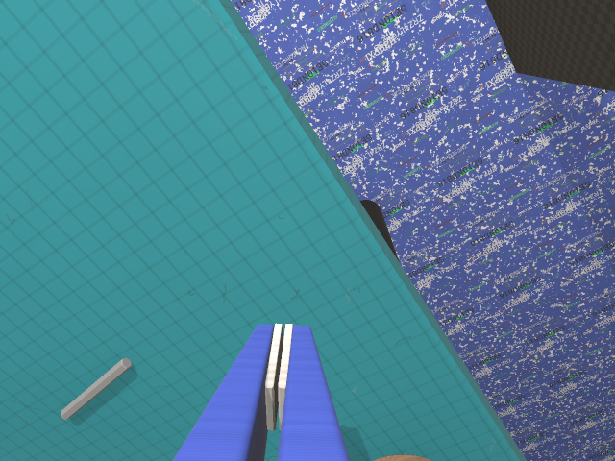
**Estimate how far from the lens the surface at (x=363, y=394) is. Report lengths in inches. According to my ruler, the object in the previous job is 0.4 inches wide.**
8.1 inches.

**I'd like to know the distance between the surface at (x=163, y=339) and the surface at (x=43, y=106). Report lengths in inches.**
4.3 inches.

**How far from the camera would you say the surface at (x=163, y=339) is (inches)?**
7.7 inches.

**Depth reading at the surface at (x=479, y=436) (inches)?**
8.5 inches.

